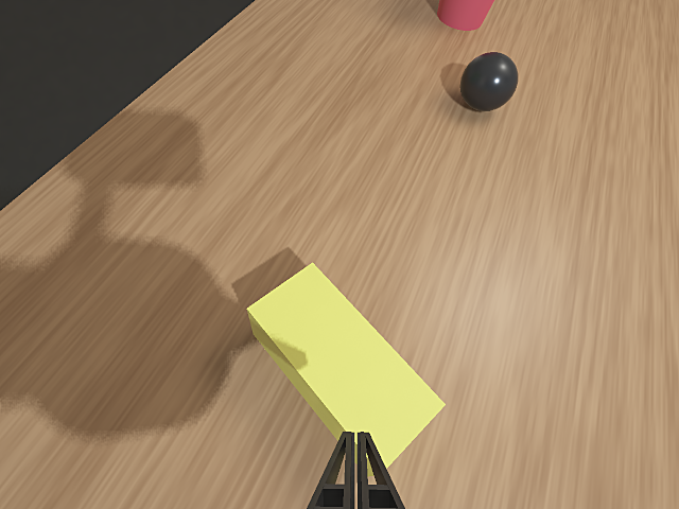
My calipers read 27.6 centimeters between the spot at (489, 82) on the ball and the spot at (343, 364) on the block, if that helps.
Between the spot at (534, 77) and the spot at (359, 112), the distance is 20.3 centimeters.
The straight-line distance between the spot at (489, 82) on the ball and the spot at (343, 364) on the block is 27.6 centimeters.
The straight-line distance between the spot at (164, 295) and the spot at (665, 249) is 37.3 centimeters.
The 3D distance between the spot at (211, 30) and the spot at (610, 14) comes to 160.7 centimeters.
